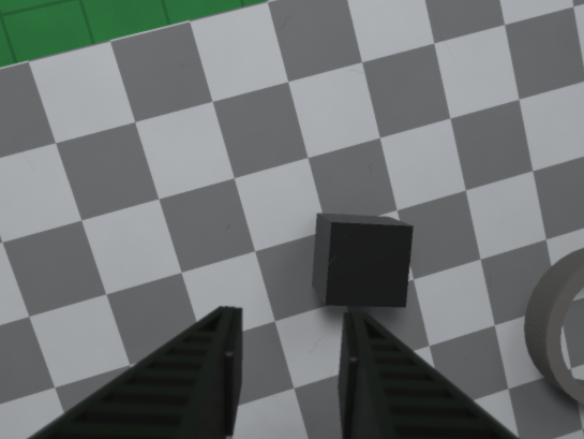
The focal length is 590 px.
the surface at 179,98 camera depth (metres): 0.309
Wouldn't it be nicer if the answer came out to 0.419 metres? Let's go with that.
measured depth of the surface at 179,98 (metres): 0.309
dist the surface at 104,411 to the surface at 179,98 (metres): 0.256
